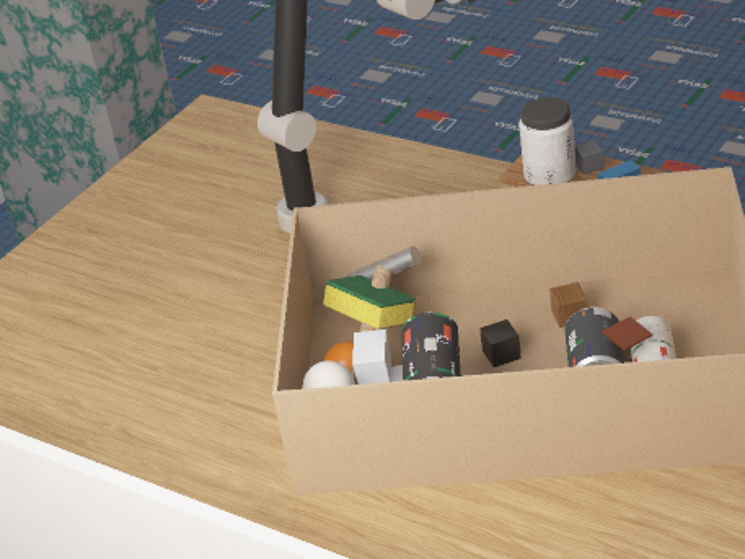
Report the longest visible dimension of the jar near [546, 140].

0.12 metres

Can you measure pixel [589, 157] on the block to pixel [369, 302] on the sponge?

0.42 metres

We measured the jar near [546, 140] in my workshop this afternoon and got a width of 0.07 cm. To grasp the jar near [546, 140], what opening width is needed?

I think there's been a mix-up: it looks like 0.07 metres, not 0.07 cm.

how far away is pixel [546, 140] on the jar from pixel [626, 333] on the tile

0.34 metres

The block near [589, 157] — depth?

2.42 metres

